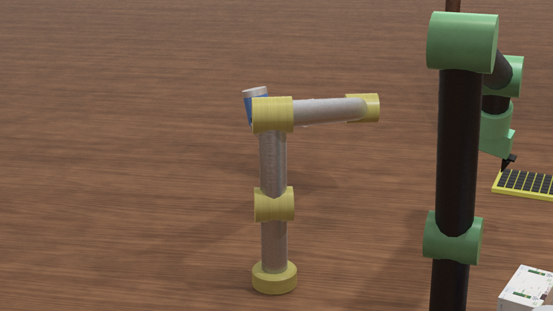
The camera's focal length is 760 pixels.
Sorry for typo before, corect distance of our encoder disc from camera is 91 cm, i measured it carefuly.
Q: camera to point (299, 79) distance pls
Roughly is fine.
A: 266 cm
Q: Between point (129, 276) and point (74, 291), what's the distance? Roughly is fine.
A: 10 cm
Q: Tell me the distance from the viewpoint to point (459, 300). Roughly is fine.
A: 113 cm
